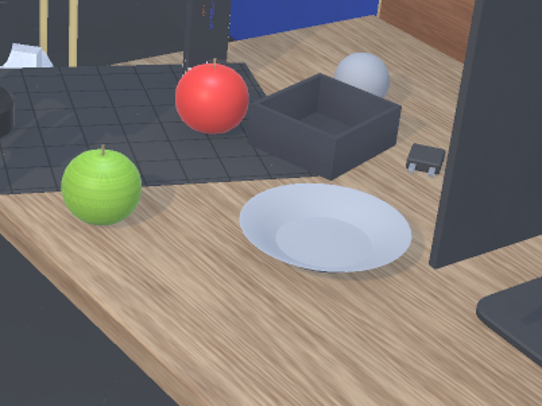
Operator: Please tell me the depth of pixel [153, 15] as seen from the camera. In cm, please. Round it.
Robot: 427 cm
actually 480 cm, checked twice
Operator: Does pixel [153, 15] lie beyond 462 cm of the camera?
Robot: yes
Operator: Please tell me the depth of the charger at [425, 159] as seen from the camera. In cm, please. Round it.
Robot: 158 cm
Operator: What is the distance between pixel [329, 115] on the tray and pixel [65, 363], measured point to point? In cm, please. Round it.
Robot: 144 cm
